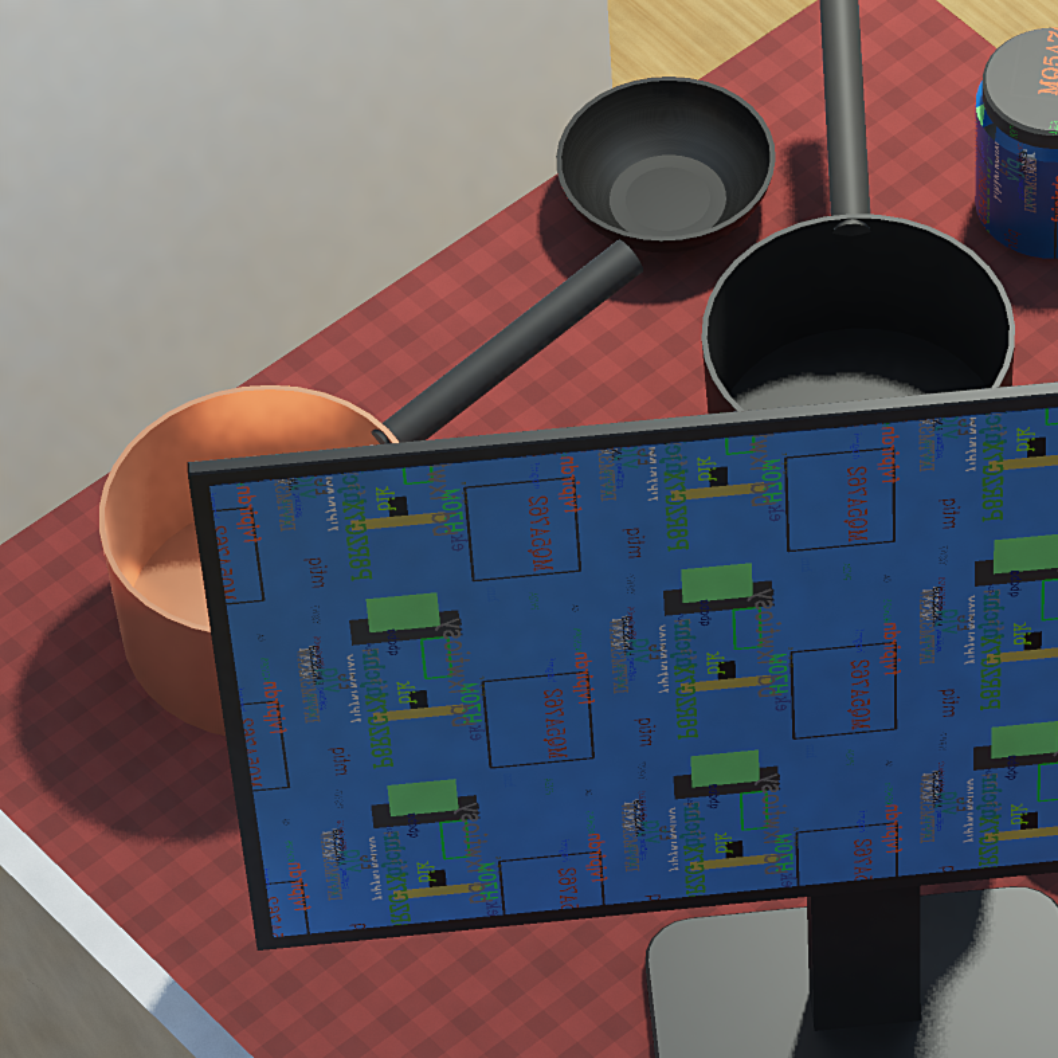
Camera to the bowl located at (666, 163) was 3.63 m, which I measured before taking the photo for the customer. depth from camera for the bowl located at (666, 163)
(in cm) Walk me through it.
Depth: about 363.0 cm (as stated)
No estimate is needed, so the answer is 363.0 cm.
